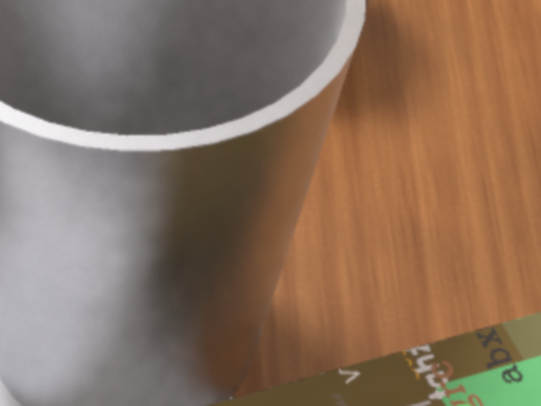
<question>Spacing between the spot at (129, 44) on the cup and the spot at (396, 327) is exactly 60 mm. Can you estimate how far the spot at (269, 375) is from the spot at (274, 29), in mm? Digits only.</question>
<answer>54</answer>
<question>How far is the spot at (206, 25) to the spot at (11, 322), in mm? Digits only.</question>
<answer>50</answer>
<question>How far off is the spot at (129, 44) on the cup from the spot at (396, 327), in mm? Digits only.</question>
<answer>60</answer>
